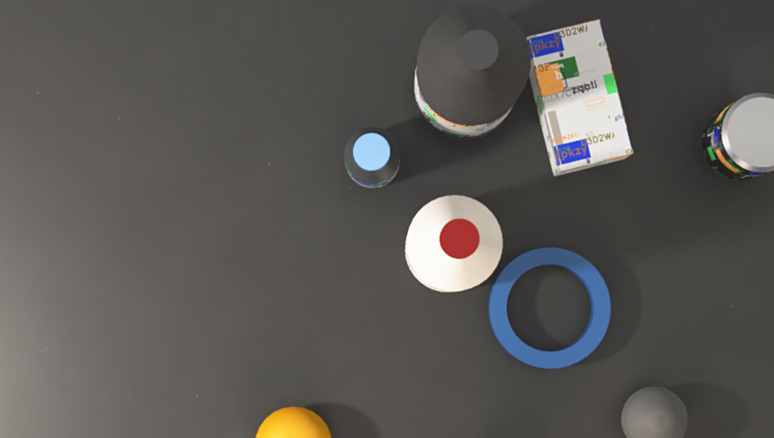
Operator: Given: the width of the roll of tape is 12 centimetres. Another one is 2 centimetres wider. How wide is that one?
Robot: That would be 14 centimetres.
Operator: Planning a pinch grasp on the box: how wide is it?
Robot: The span of the box from edge to edge is 8 centimetres.
